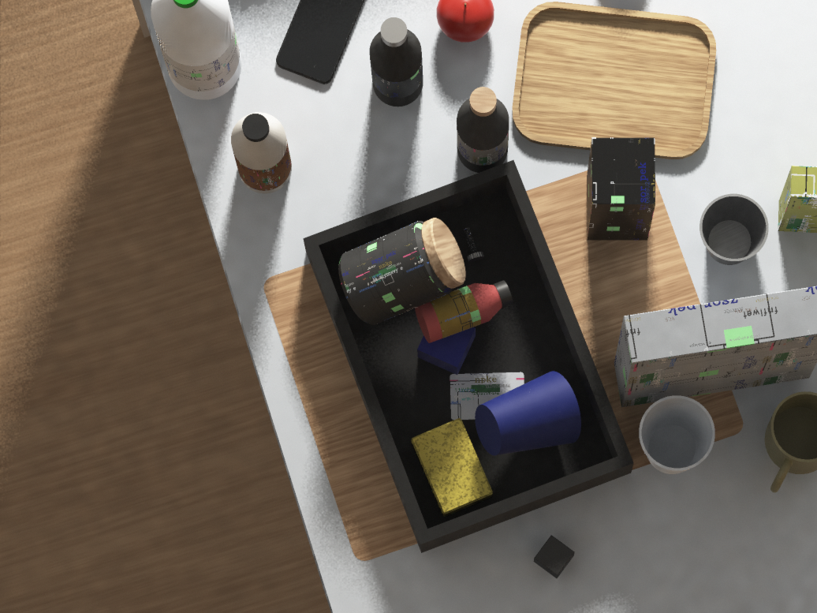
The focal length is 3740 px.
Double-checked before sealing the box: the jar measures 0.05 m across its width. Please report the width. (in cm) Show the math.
True size = 5.0 cm, as given
No estimate is needed, so the answer is 5.0 cm.
